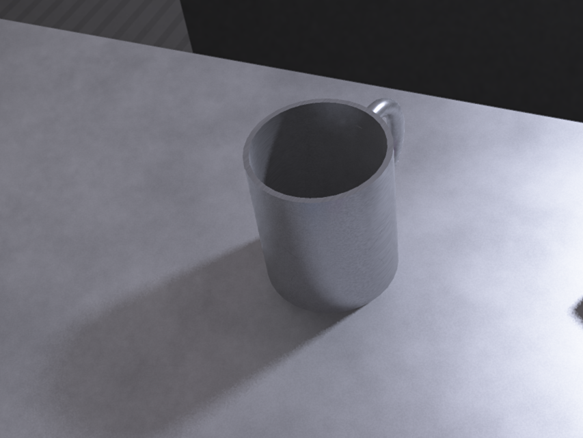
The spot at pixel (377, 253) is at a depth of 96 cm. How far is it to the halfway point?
48 cm.
